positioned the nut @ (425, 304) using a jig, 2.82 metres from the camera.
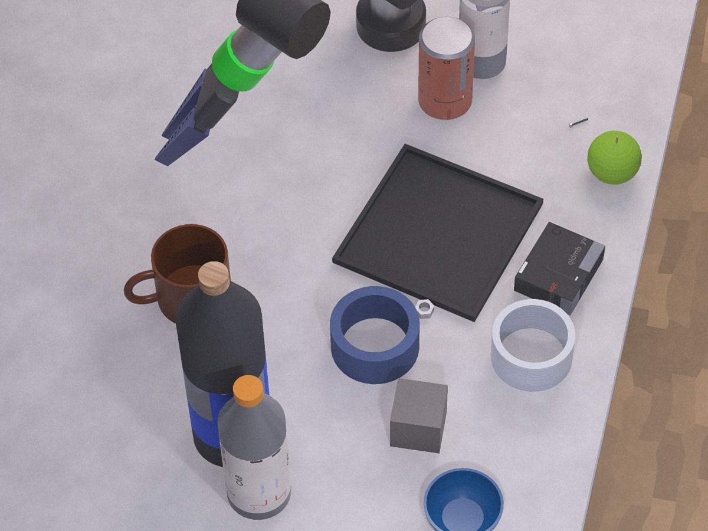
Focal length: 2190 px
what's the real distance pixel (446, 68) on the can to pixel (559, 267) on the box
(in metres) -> 0.31
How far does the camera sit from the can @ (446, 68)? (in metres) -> 2.9
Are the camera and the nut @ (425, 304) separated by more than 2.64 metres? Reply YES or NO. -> YES
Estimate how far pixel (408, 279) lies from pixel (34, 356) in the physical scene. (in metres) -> 0.49
